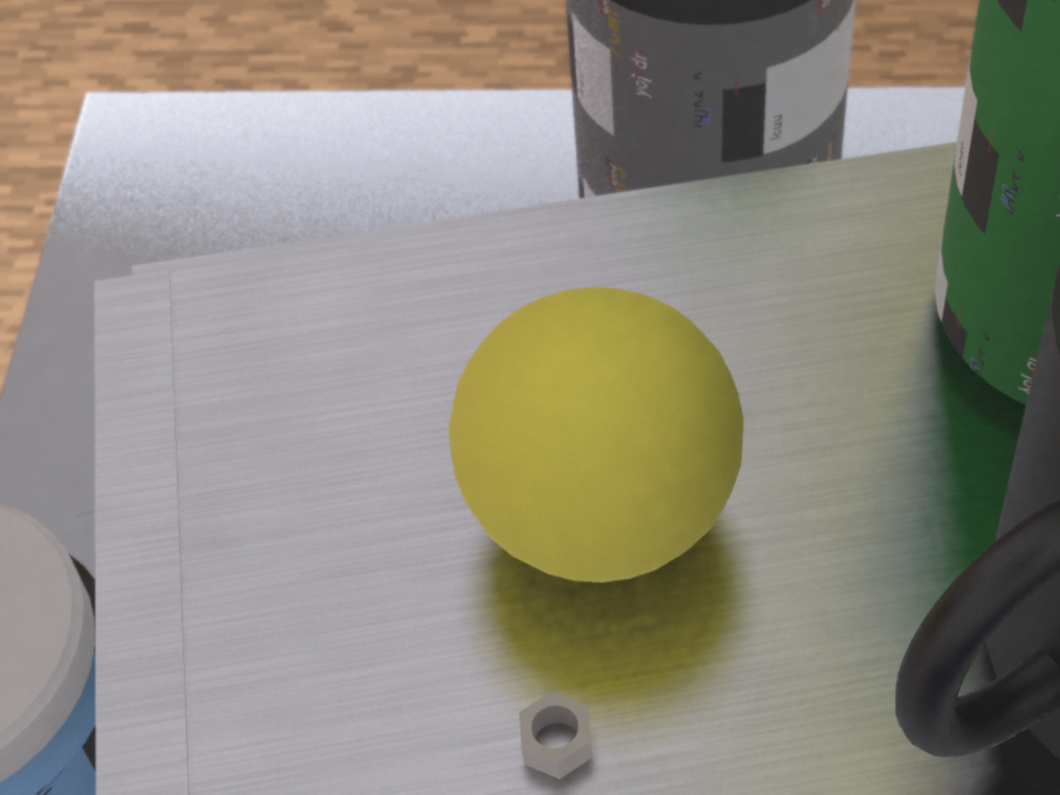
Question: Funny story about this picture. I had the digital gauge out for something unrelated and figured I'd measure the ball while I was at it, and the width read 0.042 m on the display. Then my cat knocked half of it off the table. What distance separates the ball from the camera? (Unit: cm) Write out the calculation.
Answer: Physical size = 4.2 cm, as given
Edges: (449, 425), (742, 443)
Size in the image = √((742 − 449)² + (443 − 425)²) = 294 px
Focal length ≈ 1850 px
Depth = focal length × physical size / size in the image = 1850 × 4.2 / 294 = 26.4 cm
